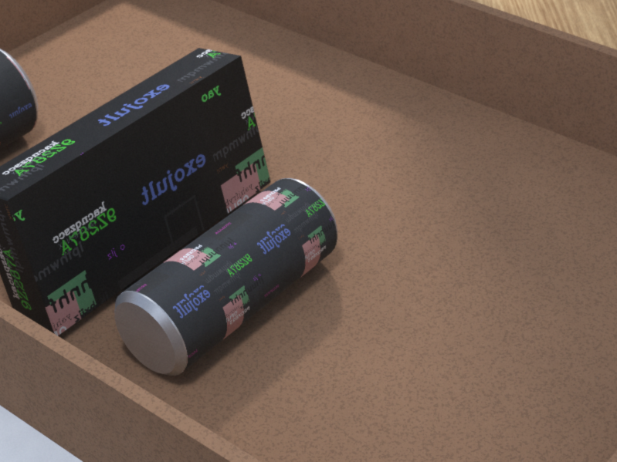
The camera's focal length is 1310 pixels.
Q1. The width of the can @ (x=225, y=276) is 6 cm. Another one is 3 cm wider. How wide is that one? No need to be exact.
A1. 9 cm

